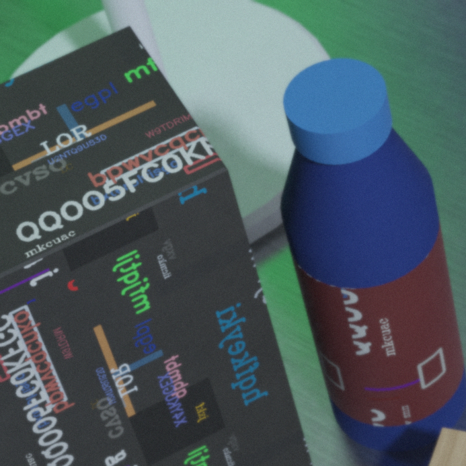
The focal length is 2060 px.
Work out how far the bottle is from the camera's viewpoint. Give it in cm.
61.2 cm.
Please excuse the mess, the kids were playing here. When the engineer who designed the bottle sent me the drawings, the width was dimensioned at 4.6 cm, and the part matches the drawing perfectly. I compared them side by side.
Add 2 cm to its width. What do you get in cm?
6.6 cm.
